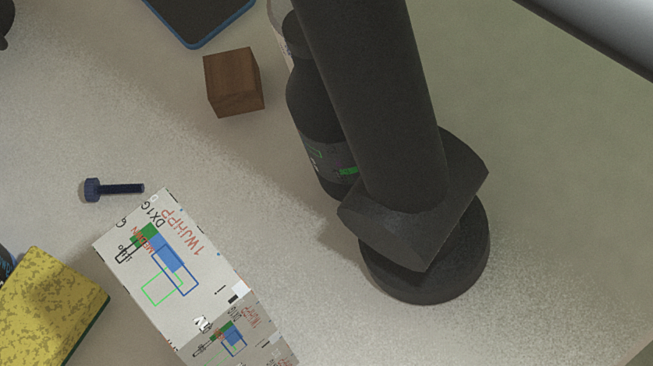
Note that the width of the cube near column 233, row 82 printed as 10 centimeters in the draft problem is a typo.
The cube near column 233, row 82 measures 4 centimeters across.
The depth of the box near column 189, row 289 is 84 centimeters.
